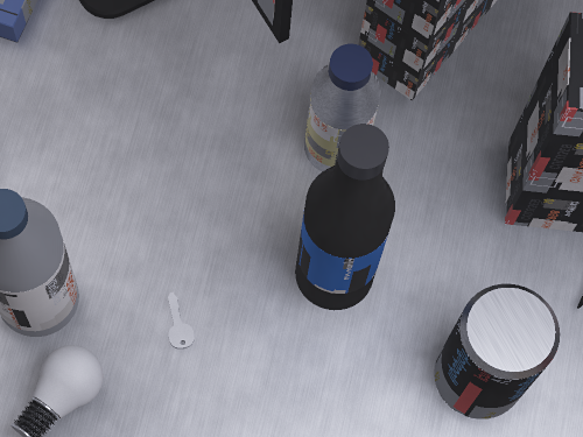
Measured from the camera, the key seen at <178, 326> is 1.007 m away.
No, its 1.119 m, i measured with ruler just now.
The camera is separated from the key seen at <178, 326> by 1.119 m.
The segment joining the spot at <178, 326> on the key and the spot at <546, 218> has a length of 0.322 m.
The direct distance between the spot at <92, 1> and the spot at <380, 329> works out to 0.396 m.
